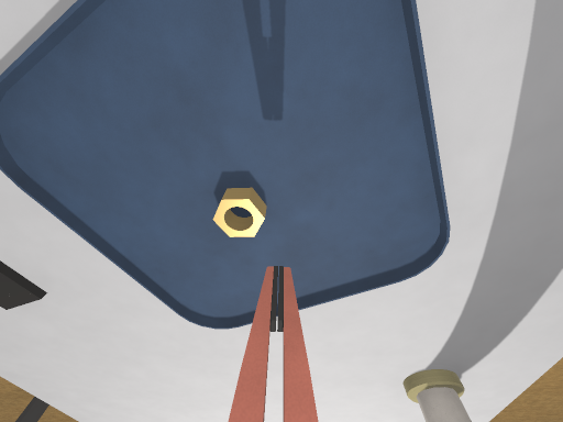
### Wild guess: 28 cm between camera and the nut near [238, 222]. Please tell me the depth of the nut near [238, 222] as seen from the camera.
20.7 cm

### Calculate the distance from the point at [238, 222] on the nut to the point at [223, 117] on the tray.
8.9 cm

